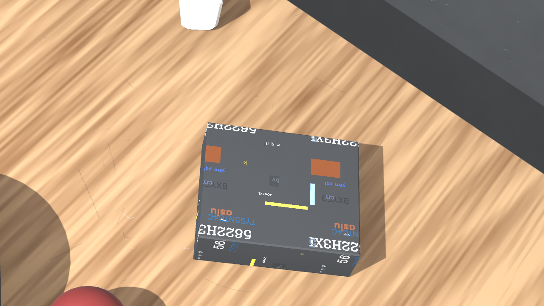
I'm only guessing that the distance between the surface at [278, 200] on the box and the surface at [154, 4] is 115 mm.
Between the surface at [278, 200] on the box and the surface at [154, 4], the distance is 171 mm.
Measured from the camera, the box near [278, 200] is 617 mm away.
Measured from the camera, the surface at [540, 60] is 1086 mm away.
